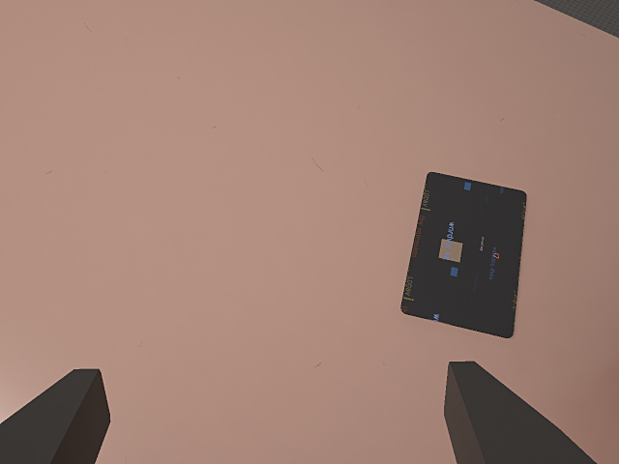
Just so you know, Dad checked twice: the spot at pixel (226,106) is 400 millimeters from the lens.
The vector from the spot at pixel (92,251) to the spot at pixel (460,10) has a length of 309 millimeters.
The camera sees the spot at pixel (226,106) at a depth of 400 millimeters.
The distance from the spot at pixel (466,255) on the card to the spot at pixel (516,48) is 174 millimeters.
